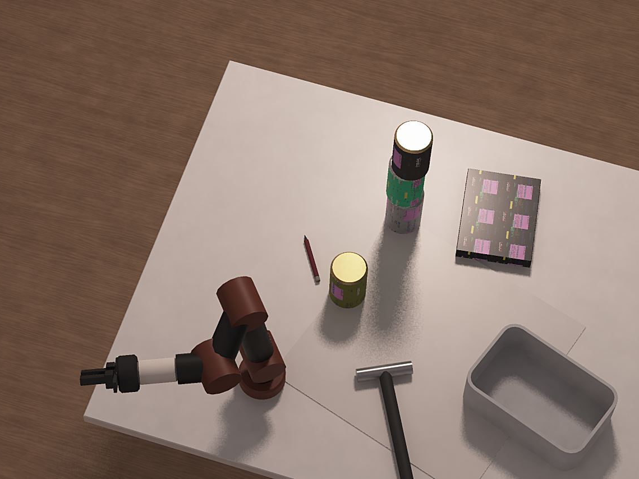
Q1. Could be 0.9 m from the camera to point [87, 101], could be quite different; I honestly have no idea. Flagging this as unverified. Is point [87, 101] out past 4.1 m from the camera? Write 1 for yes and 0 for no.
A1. 1

